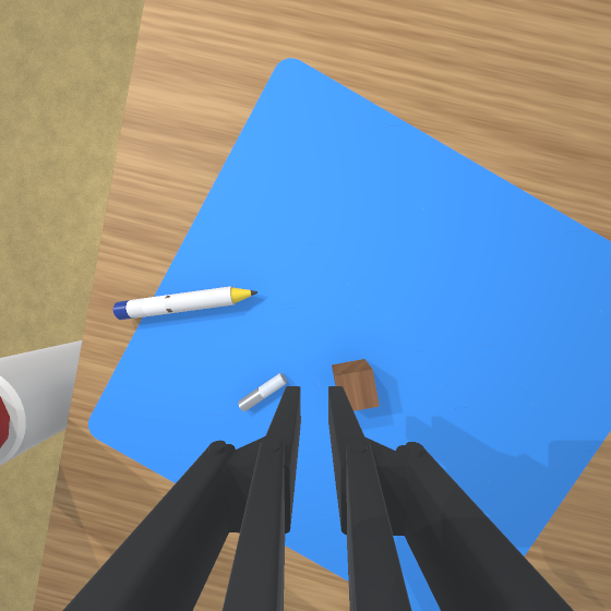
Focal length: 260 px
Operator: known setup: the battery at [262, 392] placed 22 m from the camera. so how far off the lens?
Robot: That 22 m doesn't fit this picture. I'd estimate 21.5 centimetres.
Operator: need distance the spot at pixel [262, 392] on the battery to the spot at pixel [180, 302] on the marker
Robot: 9.9 centimetres
